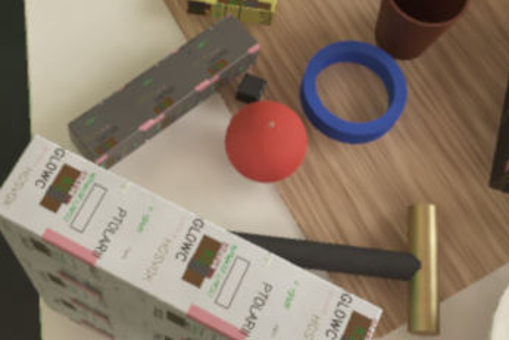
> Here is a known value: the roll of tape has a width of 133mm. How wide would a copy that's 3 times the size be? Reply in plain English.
That comes to 399mm.
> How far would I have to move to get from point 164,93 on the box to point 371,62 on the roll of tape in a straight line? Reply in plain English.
I get 293mm.
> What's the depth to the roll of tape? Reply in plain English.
That's 1116mm.
